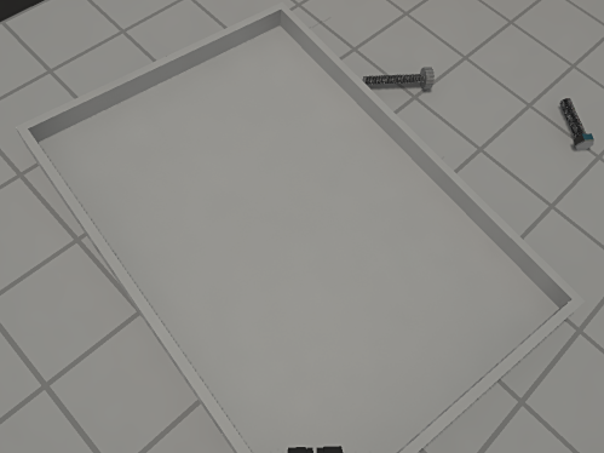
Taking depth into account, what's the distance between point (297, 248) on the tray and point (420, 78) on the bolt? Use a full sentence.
As the crow flies, point (297, 248) on the tray to point (420, 78) on the bolt is 10.4 centimeters.
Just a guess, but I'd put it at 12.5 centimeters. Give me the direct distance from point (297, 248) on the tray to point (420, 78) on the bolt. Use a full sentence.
Between point (297, 248) on the tray and point (420, 78) on the bolt, the distance is 10.4 centimeters.
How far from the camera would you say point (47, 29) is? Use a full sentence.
Relative to the camera, point (47, 29) sits at a depth of 26.5 centimeters.
